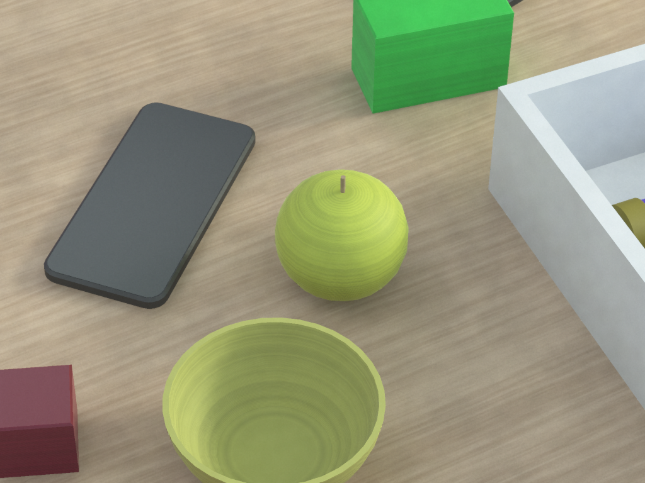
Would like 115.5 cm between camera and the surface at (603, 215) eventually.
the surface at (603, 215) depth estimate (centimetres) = 98.5
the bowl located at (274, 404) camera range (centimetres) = 99
